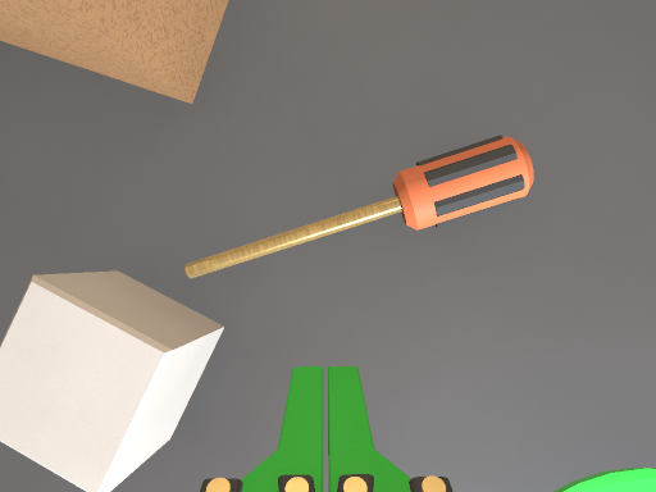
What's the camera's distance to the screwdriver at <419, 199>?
0.153 m

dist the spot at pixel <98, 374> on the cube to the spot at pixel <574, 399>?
0.161 m

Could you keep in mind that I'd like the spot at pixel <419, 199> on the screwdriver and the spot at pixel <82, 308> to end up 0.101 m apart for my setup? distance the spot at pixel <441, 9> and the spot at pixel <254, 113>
0.082 m

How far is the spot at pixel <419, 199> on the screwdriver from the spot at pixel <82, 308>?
0.109 m

